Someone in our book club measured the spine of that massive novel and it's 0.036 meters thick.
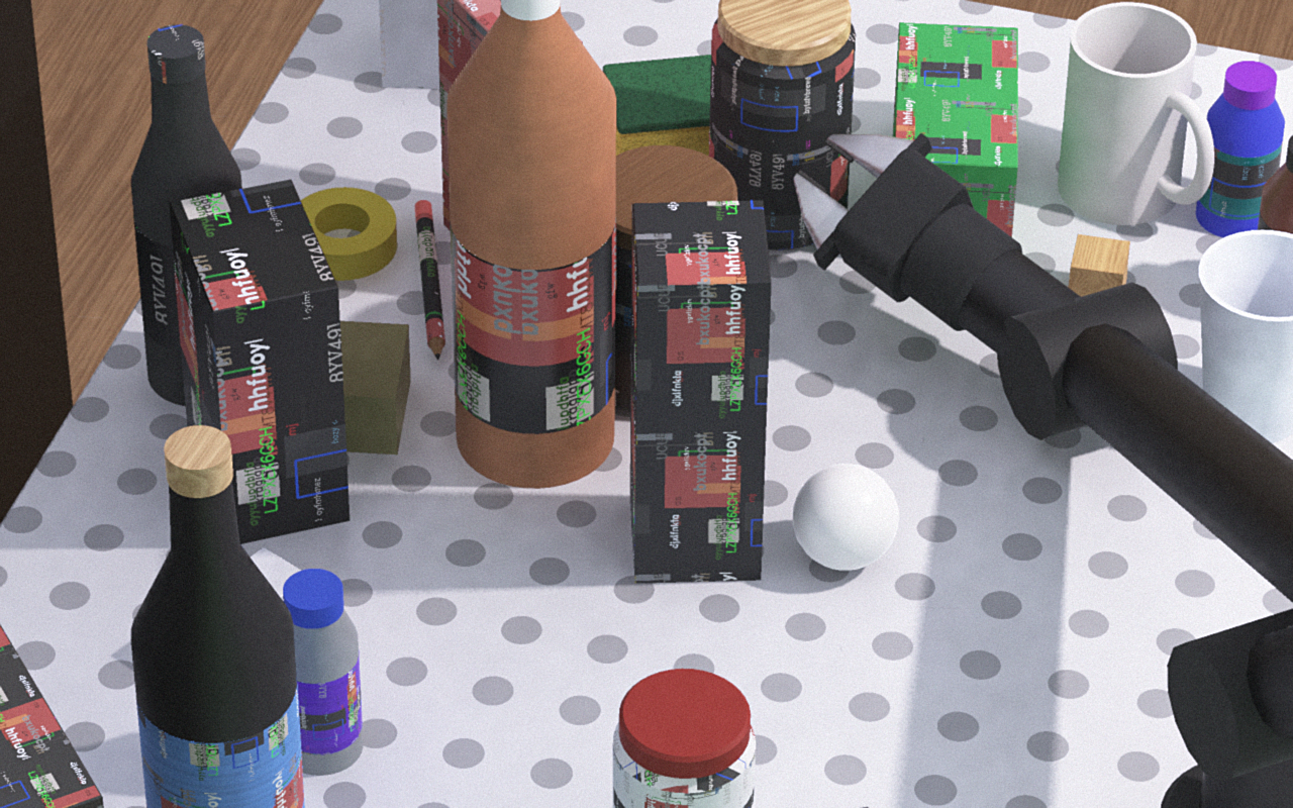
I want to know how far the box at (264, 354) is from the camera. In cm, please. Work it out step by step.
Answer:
True size ≈ 19.0 cm
Endpoints: (249, 187), (277, 536)
Size in pixels = sqrt((277 - 249)^2 + (536 - 187)^2) = 350 px
Focal length ≈ 4410 px
Distance from the camera = focal length * true size / size in pixels = 4410 * 19.0 / 350 = 239.4 cm
